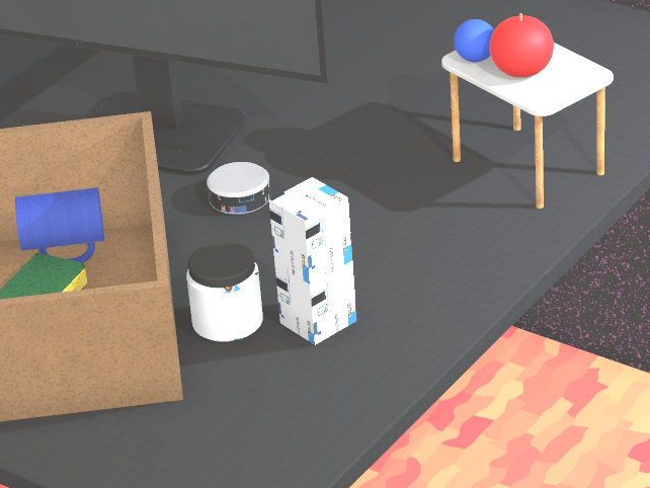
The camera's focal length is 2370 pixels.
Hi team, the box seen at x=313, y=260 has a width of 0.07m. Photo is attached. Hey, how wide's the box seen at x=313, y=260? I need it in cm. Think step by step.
Real size ≈ 7.0 cm (from the question)
So the width is 7.0 cm.
